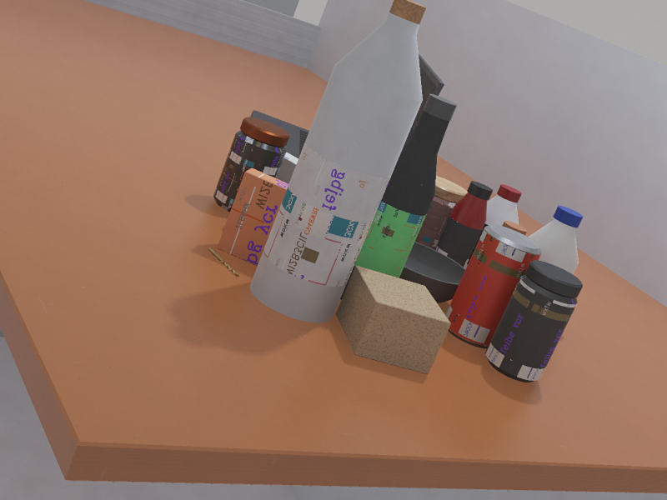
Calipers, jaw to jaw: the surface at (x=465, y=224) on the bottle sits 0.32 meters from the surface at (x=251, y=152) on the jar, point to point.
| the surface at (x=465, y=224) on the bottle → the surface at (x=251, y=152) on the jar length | 0.32 meters. |
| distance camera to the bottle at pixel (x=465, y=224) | 1.42 meters. |
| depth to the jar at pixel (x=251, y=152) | 1.32 meters. |
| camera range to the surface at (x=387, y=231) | 1.16 meters. |
